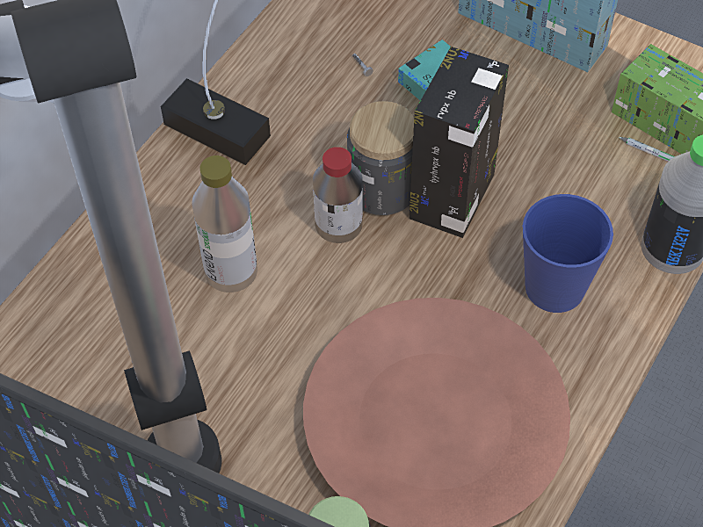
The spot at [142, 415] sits 112.2 centimeters from the camera.
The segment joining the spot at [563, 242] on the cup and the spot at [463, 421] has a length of 22.7 centimeters.
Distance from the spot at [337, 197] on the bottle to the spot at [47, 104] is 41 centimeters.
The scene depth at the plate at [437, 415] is 129.6 centimeters.
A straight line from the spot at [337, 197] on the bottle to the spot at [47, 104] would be 41 centimeters long.
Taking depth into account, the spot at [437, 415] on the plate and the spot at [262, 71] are 50.4 centimeters apart.
